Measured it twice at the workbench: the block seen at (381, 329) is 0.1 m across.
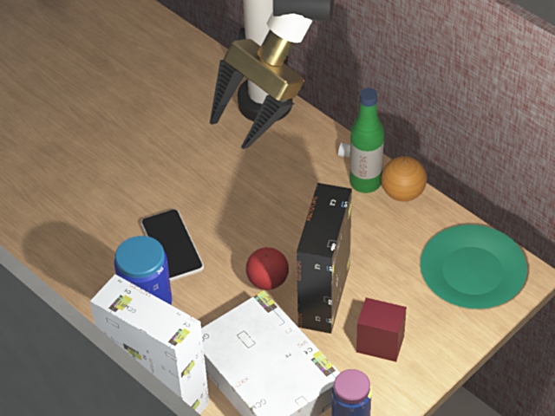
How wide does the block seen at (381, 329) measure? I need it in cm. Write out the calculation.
Physical span = 10.0 cm (given)
There's nothing to calculate: the width is 10.0 cm.
